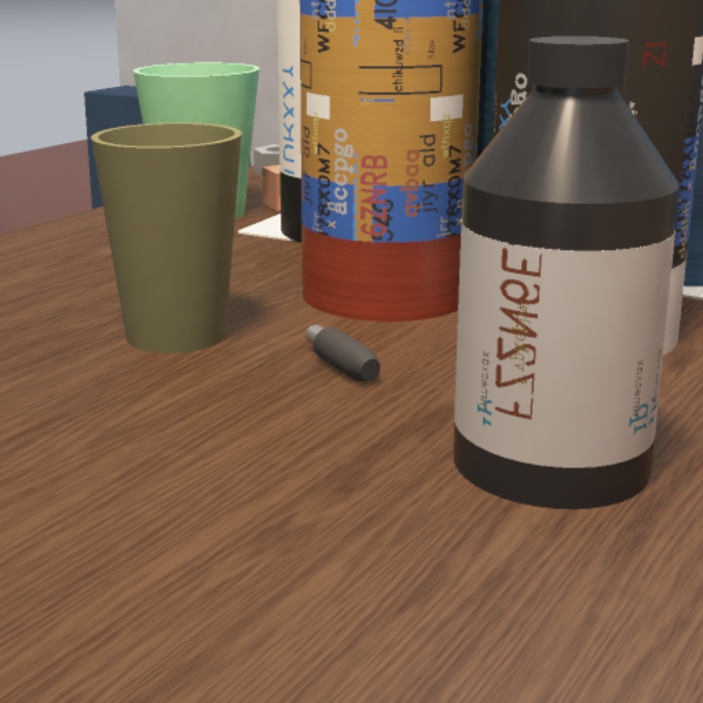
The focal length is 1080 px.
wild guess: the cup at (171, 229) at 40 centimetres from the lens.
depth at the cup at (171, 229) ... 46 centimetres.
